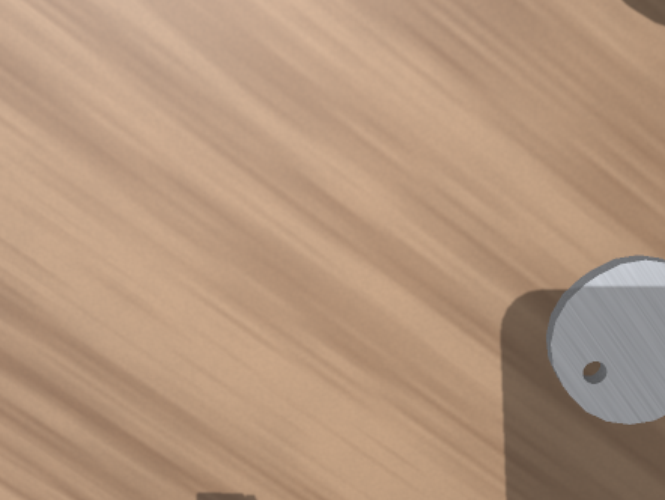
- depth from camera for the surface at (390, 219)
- 13.8 centimeters
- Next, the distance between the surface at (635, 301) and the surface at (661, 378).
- 1.4 centimeters
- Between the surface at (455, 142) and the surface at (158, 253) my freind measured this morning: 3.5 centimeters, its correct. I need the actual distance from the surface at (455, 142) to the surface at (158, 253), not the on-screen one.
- 3.5 centimeters
